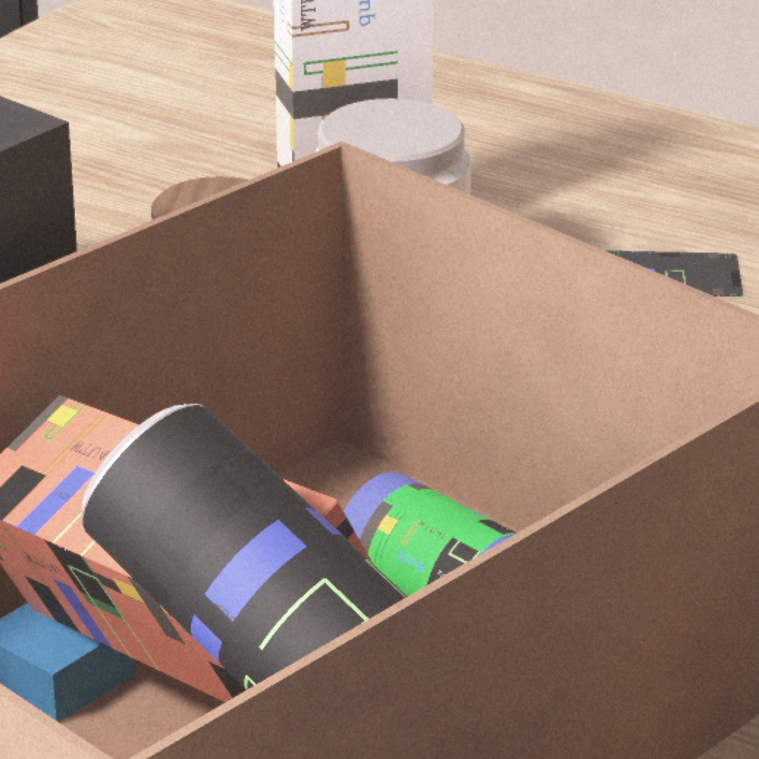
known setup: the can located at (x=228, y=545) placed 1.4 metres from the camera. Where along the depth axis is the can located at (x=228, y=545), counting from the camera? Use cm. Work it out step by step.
Depth = 140.0 cm, as given
No estimate is needed, so the answer is 140.0 cm.
